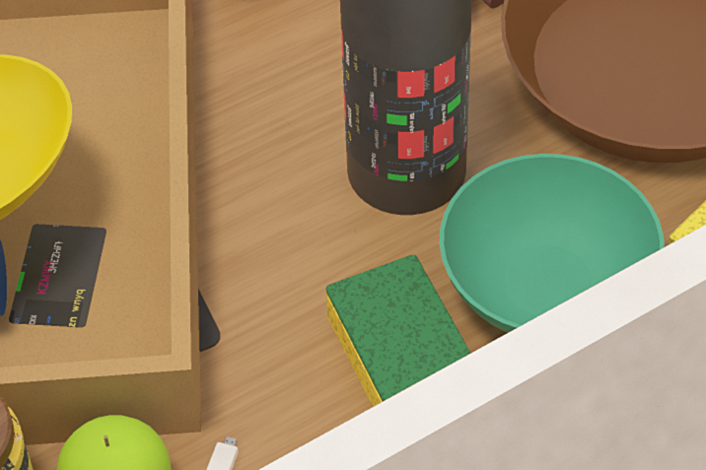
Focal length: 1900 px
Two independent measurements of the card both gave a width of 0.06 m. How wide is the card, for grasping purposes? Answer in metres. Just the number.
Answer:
0.06
